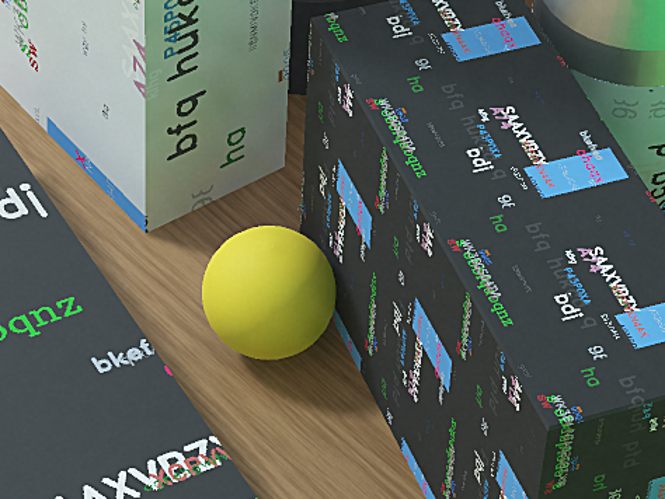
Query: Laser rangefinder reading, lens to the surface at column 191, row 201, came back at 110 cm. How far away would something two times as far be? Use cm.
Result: 220
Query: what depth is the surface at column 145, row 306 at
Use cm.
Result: 106.8
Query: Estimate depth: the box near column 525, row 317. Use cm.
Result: 90.5
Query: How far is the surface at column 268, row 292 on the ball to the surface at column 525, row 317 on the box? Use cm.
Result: 14.1
